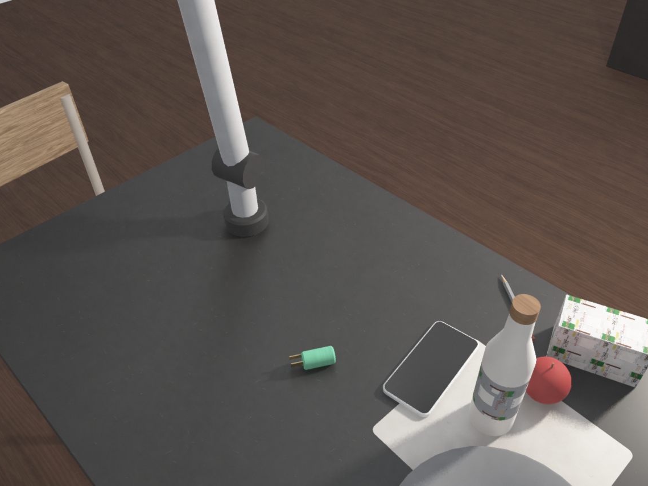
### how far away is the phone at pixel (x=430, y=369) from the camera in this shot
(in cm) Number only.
84.4

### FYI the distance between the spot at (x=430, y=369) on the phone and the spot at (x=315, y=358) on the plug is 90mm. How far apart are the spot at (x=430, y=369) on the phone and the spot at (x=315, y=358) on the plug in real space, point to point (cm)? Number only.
9

